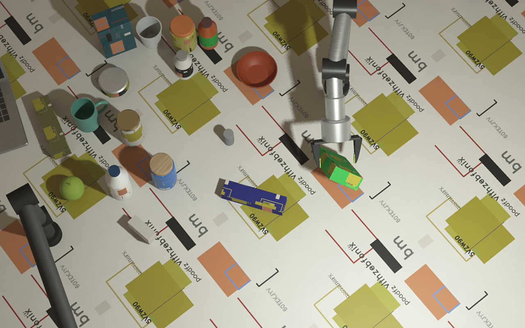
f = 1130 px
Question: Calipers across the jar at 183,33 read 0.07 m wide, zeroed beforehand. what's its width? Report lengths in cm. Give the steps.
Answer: True size = 7.0 cm (given)
No estimate is needed, so the answer is 7.0 cm.
